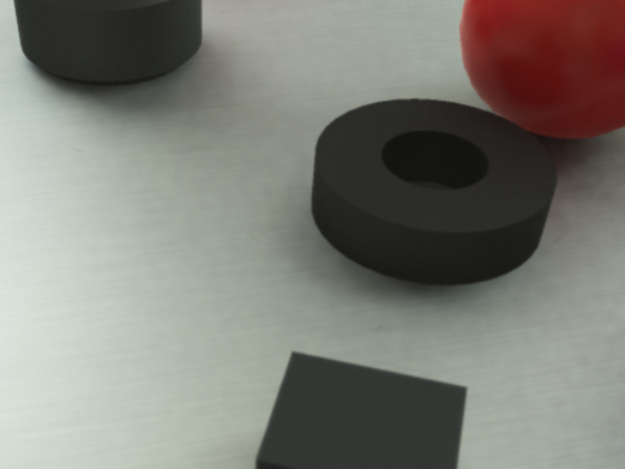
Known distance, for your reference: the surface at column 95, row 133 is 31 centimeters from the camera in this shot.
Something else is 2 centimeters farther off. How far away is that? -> 33 centimeters
